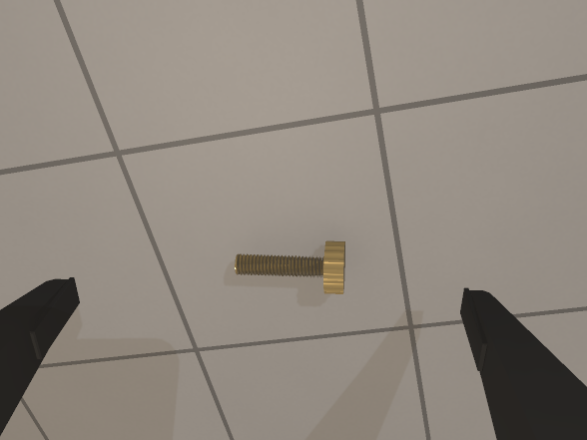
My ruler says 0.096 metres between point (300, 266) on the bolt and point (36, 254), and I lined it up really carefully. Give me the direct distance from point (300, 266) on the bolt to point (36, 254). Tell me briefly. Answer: It's 0.096 metres, as stated.
